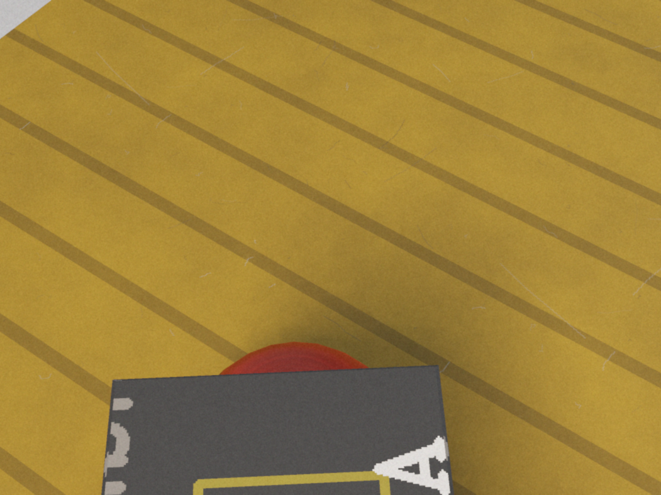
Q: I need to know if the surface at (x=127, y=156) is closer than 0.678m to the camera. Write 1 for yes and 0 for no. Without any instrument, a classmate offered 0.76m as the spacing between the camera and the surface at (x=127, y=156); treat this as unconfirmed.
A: 1
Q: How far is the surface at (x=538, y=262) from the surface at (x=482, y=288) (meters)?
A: 0.027m
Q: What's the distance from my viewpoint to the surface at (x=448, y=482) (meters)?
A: 0.194m
